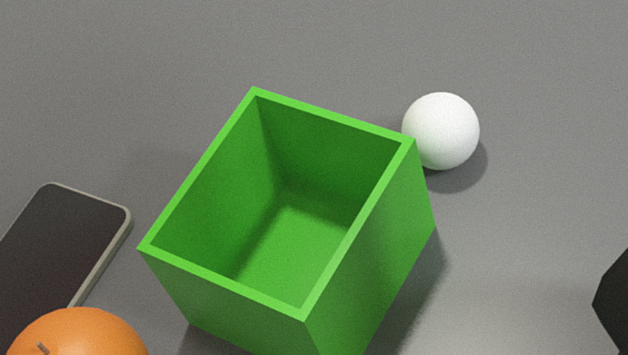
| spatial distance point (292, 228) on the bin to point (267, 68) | 12.7 cm. |
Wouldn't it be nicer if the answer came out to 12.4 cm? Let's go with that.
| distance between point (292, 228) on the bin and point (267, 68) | 12.7 cm. |
